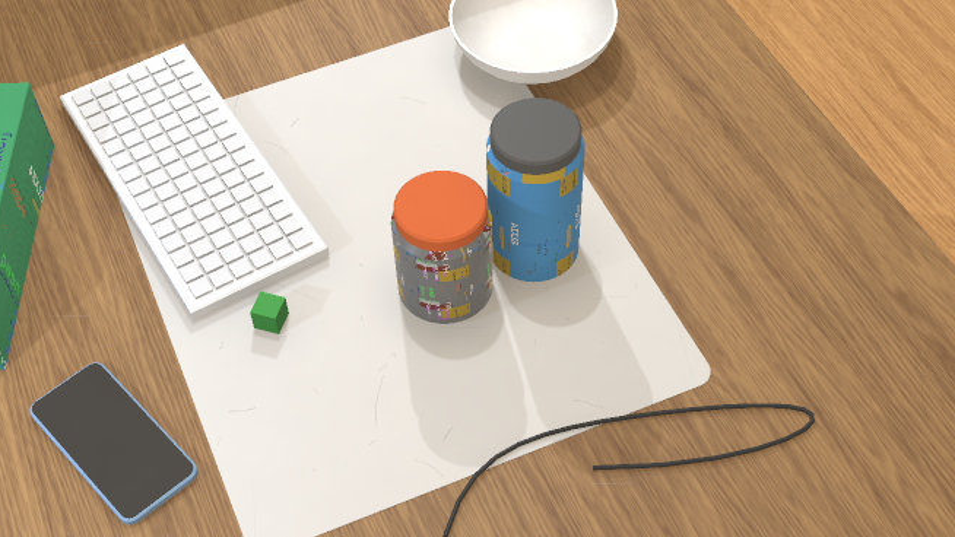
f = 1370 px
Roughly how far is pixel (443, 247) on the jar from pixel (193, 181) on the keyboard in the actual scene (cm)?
28.6 centimetres
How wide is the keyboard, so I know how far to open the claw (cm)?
13 centimetres
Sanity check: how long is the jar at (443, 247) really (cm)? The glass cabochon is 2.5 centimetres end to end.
12.6 centimetres
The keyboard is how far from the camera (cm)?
122.4 centimetres
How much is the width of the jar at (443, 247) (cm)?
7.6 centimetres
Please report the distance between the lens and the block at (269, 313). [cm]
112.7 centimetres
